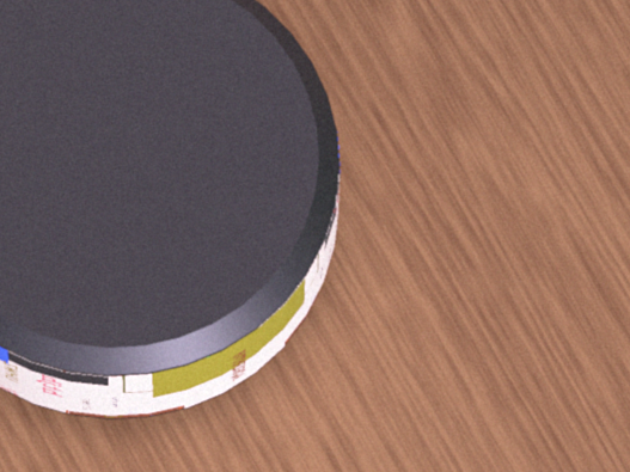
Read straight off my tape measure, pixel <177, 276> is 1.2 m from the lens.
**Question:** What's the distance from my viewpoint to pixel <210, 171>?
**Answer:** 1.2 m.

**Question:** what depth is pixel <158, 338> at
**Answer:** 1.2 m.

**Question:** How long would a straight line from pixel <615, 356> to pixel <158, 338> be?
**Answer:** 0.1 m.

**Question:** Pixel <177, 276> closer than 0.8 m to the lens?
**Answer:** No.

